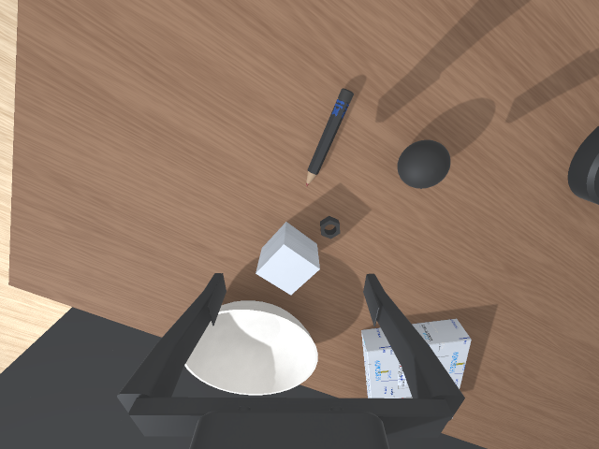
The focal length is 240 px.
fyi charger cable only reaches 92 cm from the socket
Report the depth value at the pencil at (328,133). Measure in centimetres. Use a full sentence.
Relative to the camera, the pencil at (328,133) sits at a depth of 19.8 cm.
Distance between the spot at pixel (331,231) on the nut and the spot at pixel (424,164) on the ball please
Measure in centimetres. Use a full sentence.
In the real scene, the spot at pixel (331,231) on the nut and the spot at pixel (424,164) on the ball are separated by 10.6 cm, point to point.
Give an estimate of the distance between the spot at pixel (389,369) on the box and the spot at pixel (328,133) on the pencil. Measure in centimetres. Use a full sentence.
The direct distance between the spot at pixel (389,369) on the box and the spot at pixel (328,133) on the pencil works out to 31 cm.
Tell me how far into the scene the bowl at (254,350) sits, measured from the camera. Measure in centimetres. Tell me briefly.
The camera depth at the bowl at (254,350) is 34.1 cm.
